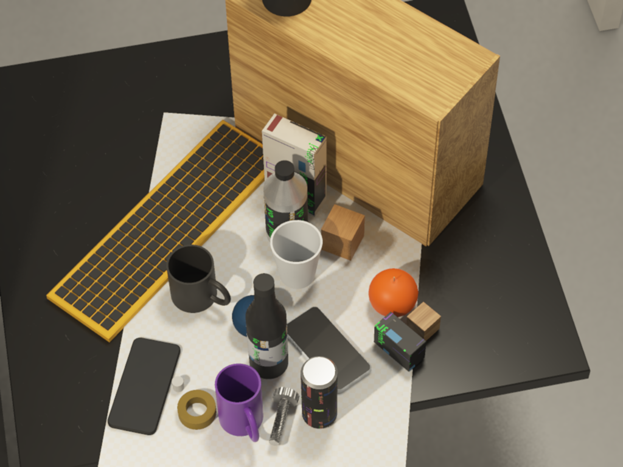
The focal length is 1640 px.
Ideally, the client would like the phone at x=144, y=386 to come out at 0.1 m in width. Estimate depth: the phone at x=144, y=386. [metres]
It's 2.47 m away.
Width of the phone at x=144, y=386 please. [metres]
Looks like 0.08 m.
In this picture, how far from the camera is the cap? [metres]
Roughly 2.46 m from the viewpoint.
